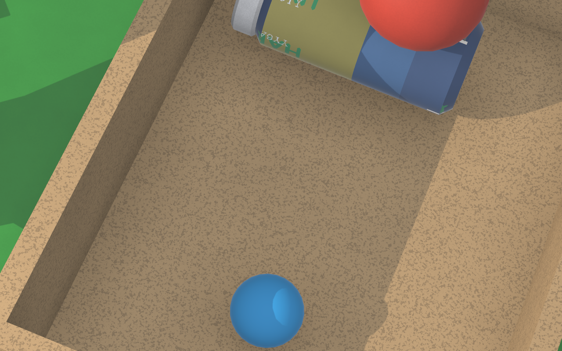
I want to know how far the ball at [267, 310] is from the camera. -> 97.8cm
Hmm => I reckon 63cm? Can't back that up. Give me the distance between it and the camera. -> 97.8cm
